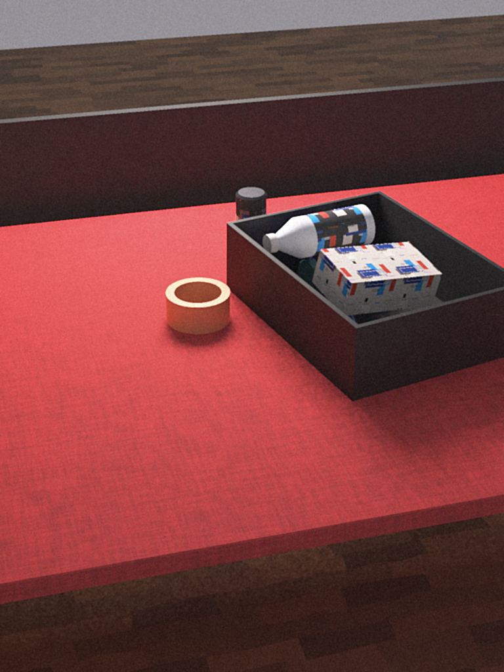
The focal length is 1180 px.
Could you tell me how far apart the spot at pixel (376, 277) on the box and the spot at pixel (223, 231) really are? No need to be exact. It comes to 0.5 m.
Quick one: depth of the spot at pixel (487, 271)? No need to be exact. About 1.8 m.
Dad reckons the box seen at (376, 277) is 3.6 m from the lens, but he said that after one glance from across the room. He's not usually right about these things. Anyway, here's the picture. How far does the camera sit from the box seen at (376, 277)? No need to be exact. Roughly 1.7 m.
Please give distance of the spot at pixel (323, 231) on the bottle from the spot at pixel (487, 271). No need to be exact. They're about 0.3 m apart.
